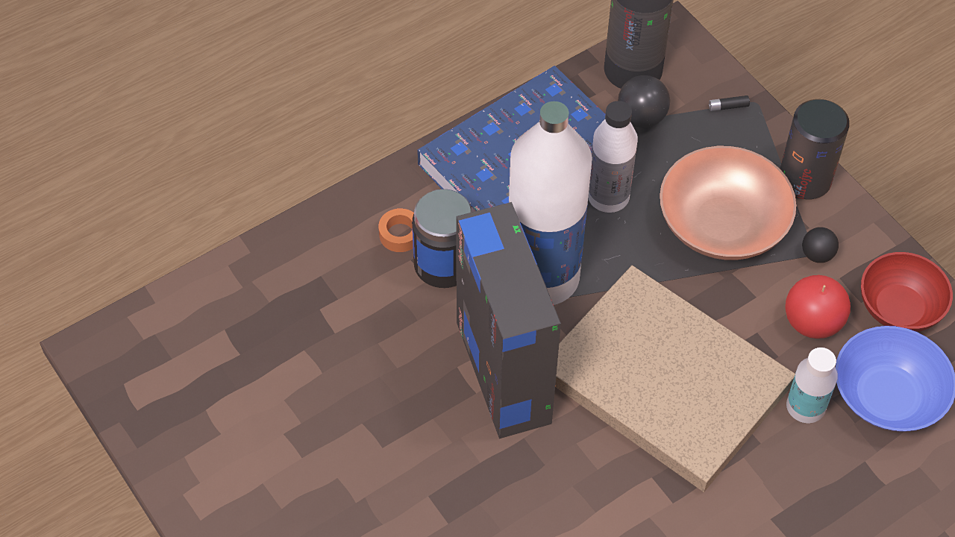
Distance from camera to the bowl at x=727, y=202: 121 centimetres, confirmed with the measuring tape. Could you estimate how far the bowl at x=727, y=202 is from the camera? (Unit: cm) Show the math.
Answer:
Depth ≈ 121.0 cm (your figure)
No estimate is needed, so the answer is 121.0 cm.
